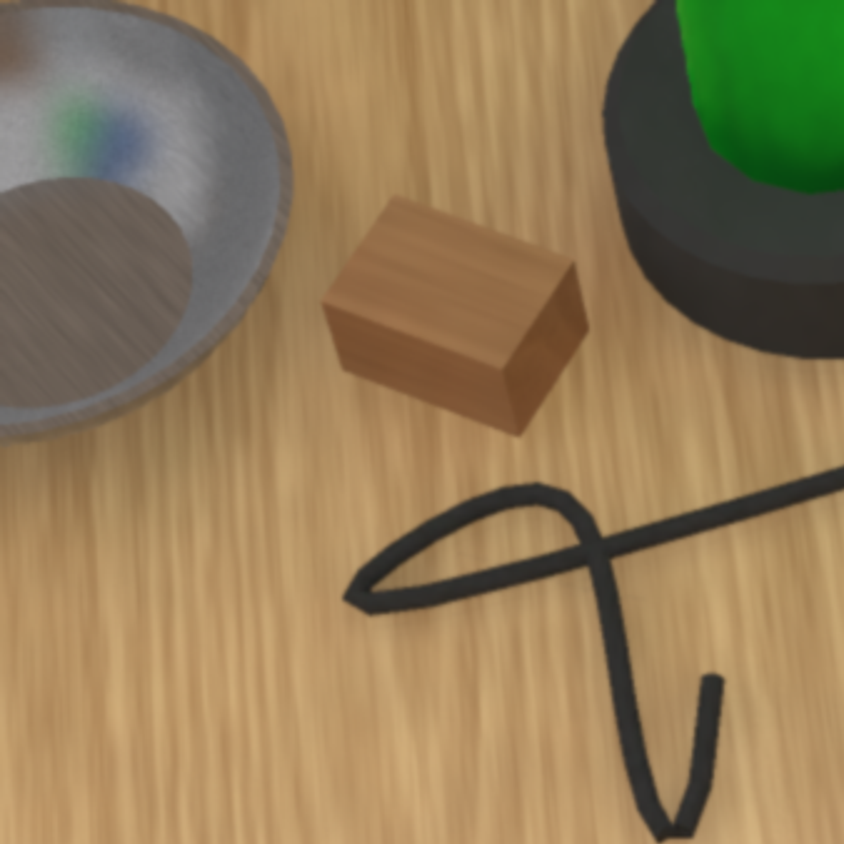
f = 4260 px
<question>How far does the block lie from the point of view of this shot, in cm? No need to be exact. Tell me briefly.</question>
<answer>Looks like 90 centimetres.</answer>
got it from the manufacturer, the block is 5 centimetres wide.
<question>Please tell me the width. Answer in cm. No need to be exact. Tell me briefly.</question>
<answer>5 centimetres, as you mentioned.</answer>
